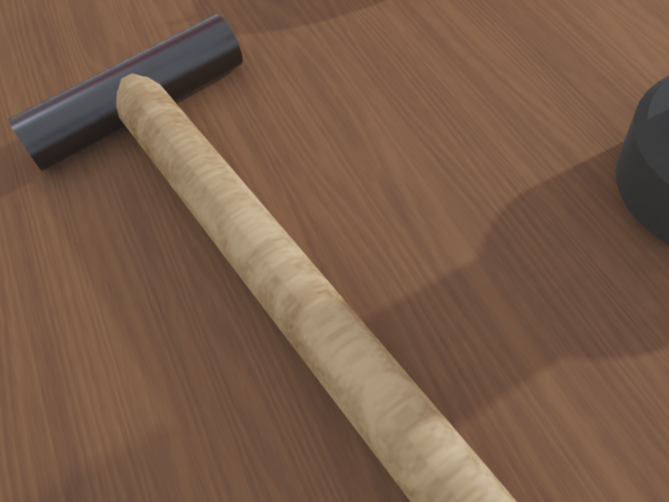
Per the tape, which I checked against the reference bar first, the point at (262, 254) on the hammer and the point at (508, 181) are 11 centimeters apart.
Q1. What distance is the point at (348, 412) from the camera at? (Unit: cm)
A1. 21

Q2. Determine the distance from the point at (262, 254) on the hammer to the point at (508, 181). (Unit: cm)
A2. 11

